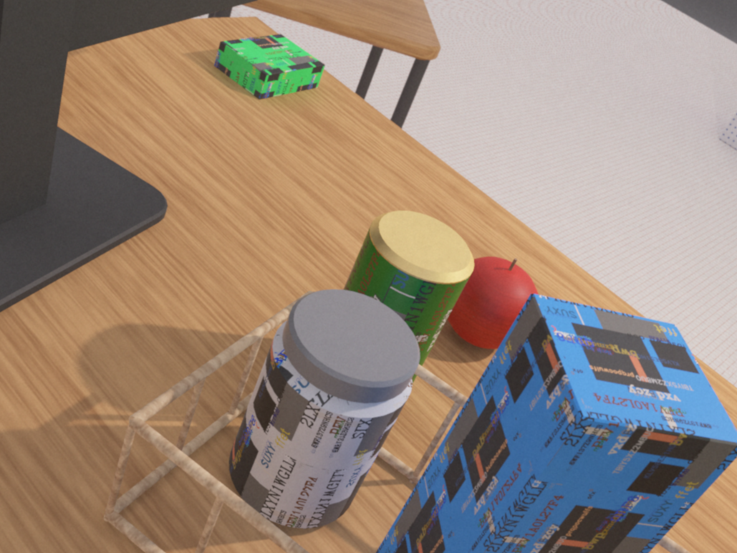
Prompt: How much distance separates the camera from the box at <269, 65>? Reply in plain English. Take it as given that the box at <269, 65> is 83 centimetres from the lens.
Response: The depth is 83 centimetres.

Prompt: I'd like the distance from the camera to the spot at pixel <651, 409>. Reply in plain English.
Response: 30.5 centimetres.

